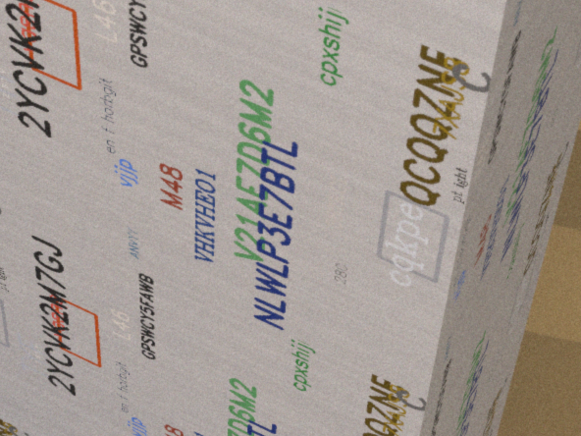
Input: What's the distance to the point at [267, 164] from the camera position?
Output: 231 mm.
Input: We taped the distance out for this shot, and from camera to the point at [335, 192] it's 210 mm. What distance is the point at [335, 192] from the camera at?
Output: 210 mm.
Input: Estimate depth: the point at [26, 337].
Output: 273 mm.
